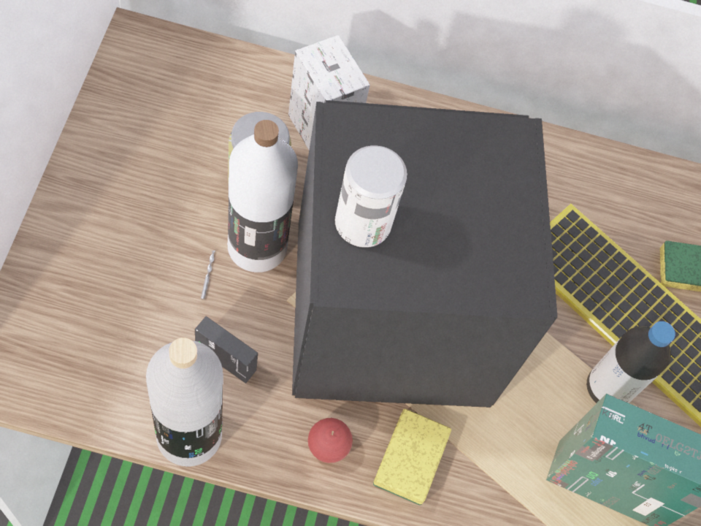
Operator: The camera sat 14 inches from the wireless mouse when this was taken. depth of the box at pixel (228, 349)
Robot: 56.3 inches.
